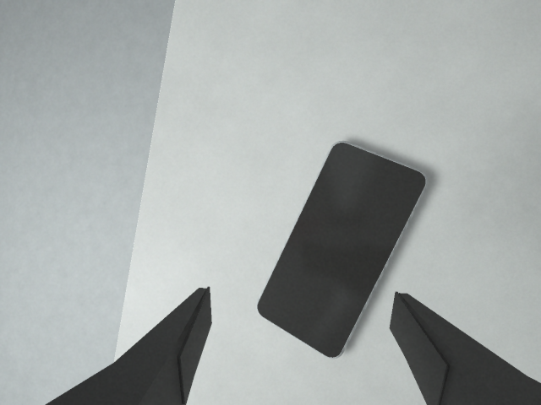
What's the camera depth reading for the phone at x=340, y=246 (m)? Approximately 0.212 meters
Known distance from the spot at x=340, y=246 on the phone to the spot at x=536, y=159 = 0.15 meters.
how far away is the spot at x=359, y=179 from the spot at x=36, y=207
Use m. Approximately 1.79 meters
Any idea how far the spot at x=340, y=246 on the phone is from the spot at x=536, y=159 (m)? 0.15 meters
